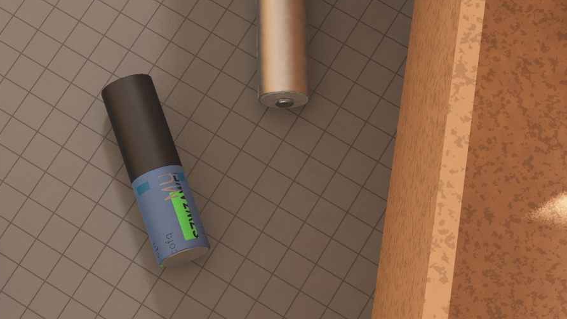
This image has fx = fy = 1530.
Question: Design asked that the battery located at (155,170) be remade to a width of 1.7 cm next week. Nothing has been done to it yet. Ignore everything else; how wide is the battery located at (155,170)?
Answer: Around 1.4 cm

